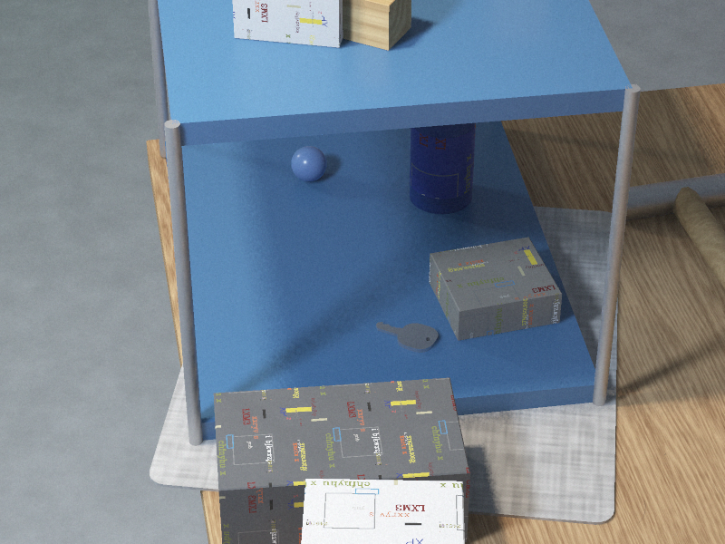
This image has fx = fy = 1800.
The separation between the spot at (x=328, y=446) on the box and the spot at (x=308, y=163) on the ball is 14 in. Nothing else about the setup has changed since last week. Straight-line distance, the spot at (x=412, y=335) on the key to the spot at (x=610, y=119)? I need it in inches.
14.5 in
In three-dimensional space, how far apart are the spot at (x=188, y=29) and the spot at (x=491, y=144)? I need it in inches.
15.8 in
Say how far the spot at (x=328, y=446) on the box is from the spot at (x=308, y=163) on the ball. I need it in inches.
14 in
